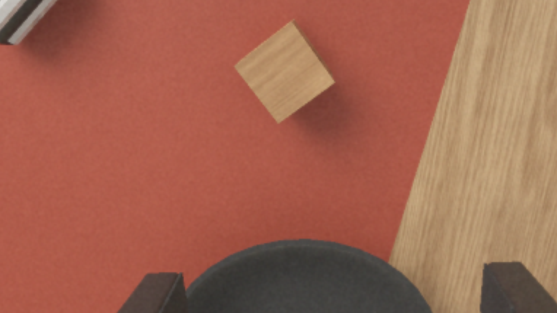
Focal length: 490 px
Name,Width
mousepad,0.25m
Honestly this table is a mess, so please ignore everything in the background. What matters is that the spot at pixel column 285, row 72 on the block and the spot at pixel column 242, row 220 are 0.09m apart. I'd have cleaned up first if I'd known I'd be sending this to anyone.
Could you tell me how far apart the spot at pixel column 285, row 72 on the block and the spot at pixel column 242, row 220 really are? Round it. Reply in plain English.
0.09m, as you mentioned.
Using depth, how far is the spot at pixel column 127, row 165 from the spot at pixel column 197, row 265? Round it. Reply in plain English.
0.07m
